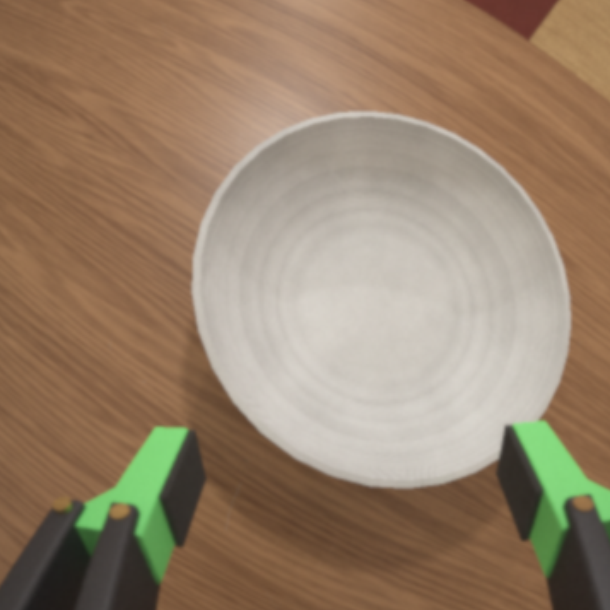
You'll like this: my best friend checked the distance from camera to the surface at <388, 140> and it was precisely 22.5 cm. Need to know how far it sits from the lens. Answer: Depth: 22.5 cm.
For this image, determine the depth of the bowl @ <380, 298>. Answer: It's 22.7 cm away.
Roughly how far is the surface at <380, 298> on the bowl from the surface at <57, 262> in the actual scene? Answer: It comes to 15.7 cm.
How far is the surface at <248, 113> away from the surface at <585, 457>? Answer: It comes to 26.4 cm.
